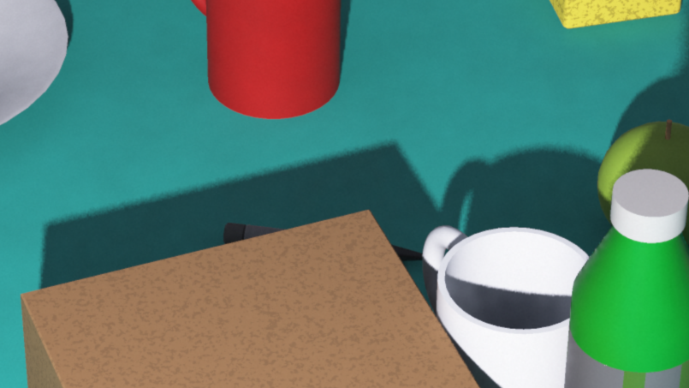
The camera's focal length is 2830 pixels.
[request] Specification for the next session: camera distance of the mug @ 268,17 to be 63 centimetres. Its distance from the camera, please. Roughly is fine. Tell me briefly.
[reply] Approximately 139 centimetres.
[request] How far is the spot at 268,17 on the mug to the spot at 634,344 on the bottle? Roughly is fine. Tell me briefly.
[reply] Around 34 centimetres.
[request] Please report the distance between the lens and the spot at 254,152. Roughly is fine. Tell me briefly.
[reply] 141 centimetres or so.
